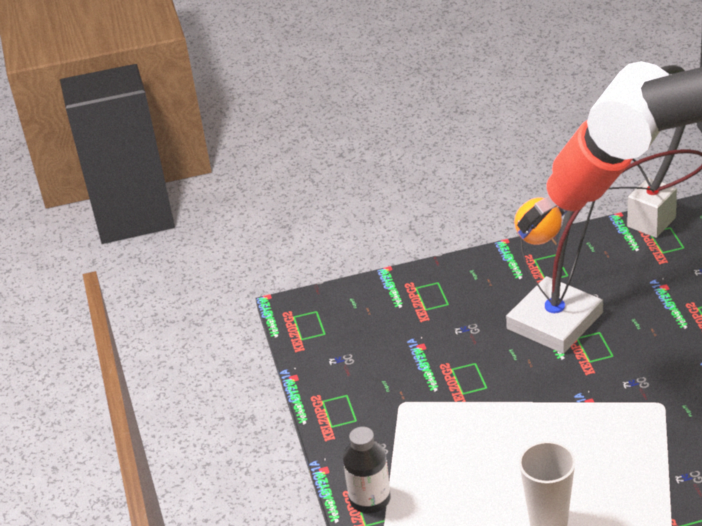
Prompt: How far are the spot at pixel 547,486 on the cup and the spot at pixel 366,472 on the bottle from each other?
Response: 0.24 meters

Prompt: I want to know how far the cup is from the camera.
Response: 1.92 meters

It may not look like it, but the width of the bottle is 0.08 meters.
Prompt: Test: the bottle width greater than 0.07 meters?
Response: yes

